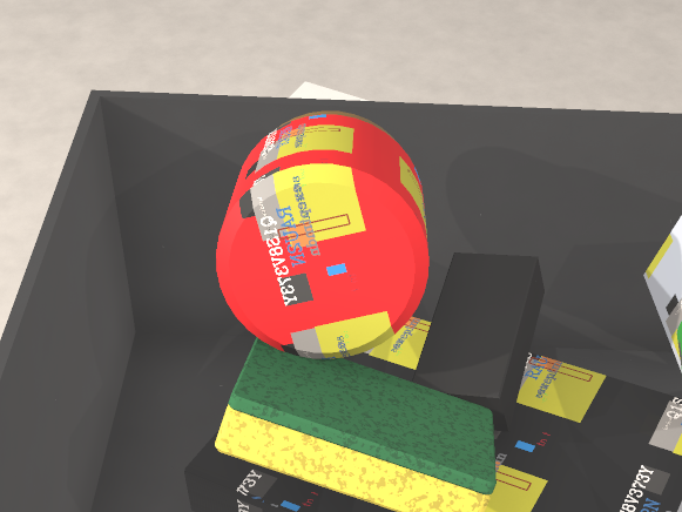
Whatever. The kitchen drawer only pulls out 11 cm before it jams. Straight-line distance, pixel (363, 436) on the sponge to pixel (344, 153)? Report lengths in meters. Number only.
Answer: 0.117
